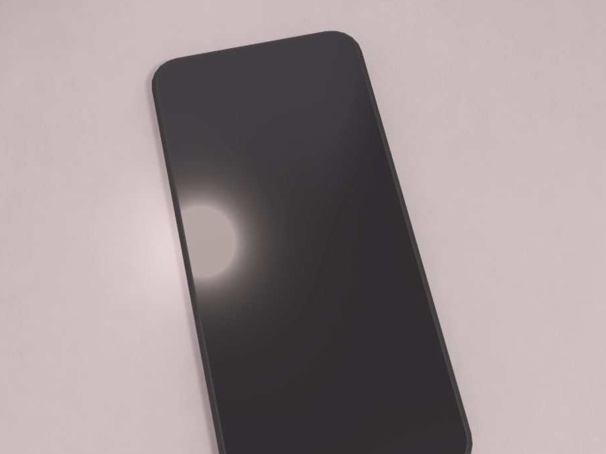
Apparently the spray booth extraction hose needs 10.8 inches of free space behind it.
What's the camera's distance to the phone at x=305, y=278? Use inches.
Looks like 8.5 inches.
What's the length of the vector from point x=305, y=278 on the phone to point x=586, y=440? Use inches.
Straight line: 3.7 inches.
